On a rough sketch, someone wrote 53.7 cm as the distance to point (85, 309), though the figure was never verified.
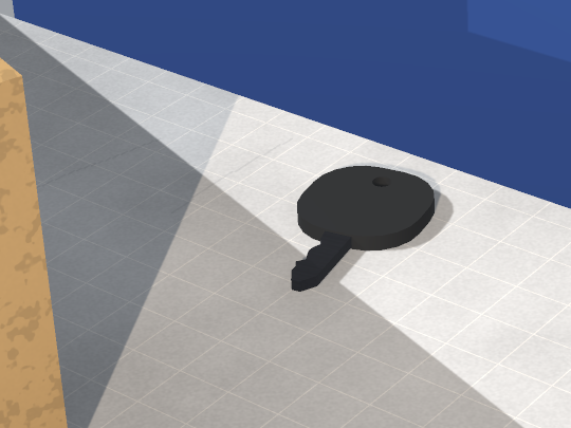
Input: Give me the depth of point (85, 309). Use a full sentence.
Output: The range from the camera to point (85, 309) is 41.8 cm.
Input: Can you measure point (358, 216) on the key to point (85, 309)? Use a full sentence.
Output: The direct distance between point (358, 216) on the key and point (85, 309) works out to 5.8 cm.
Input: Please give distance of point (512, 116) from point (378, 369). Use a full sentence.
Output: In the real scene, point (512, 116) and point (378, 369) are separated by 51.7 cm, point to point.
